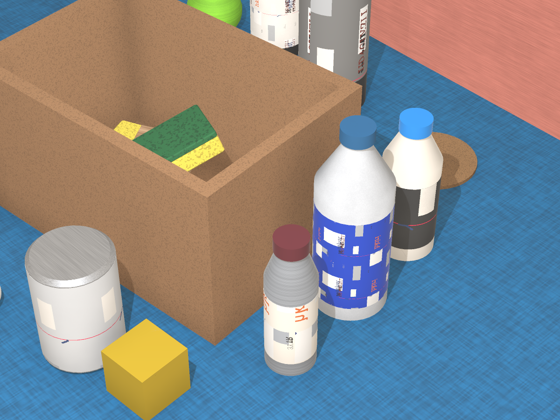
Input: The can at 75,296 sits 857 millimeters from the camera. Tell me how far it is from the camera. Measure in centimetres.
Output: 85.7 cm.
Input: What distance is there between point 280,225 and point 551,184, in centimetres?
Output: 30.2 cm.
